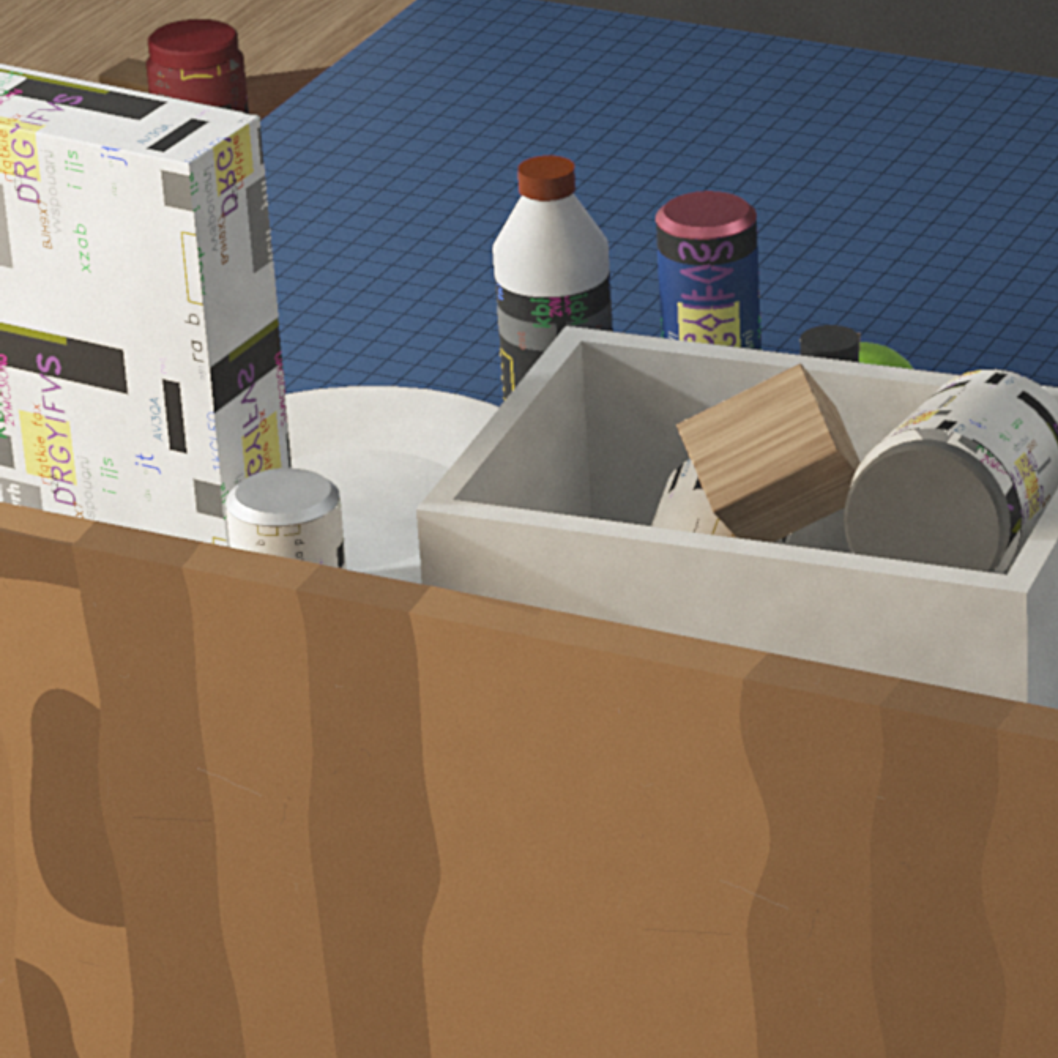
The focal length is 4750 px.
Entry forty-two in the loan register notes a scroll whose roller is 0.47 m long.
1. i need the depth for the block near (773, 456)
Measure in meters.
About 2.24 m
